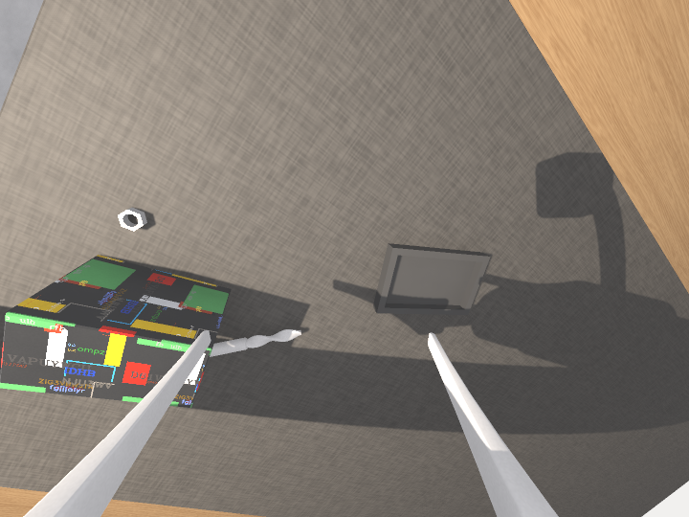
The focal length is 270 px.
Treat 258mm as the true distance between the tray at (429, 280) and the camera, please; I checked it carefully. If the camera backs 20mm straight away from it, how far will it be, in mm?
278mm
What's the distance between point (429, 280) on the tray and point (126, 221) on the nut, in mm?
244mm
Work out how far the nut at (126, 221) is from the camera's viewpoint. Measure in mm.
181mm
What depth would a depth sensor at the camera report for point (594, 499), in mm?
599mm
